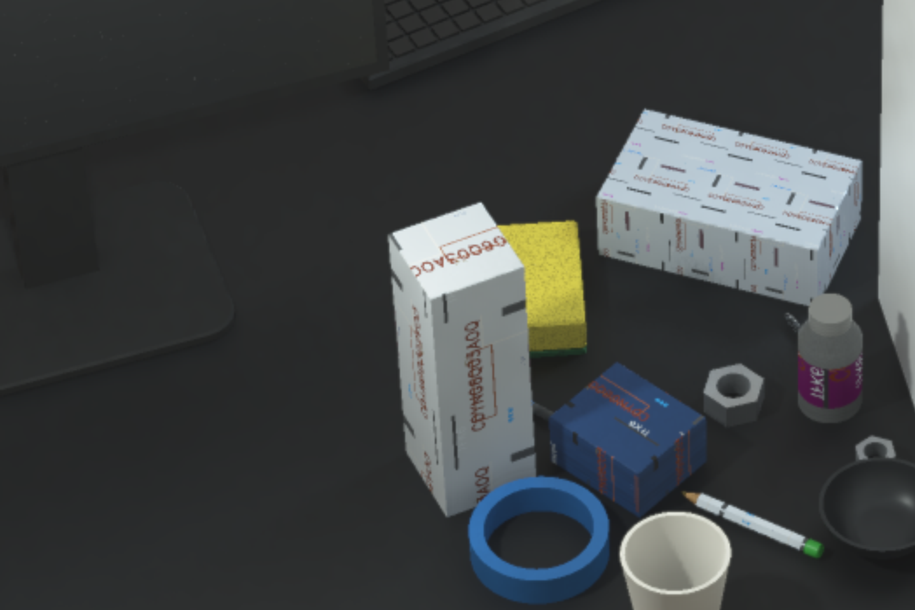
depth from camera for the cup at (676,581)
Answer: ~3.28 m
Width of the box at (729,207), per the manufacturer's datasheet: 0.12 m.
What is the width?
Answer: 0.12 m
